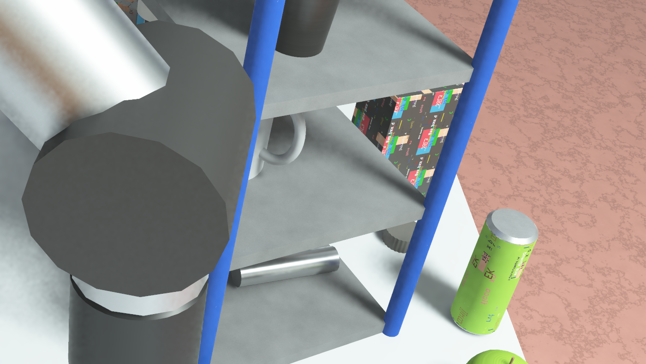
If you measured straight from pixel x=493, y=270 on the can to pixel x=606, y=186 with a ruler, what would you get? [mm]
2163mm

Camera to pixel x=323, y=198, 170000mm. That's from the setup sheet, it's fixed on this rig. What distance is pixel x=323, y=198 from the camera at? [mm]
Roughly 906mm. The 170000mm figure must have the wrong number or unit.

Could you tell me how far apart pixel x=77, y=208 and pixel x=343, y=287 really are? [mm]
636mm

